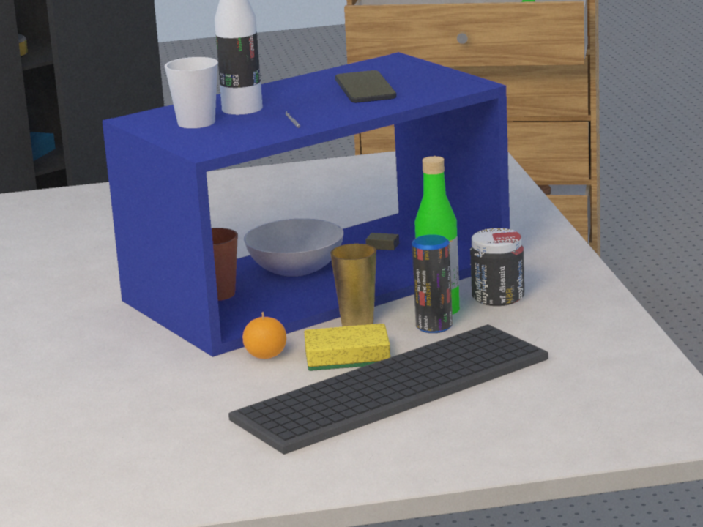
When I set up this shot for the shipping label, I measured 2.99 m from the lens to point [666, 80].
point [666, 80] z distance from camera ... 2.99 m.
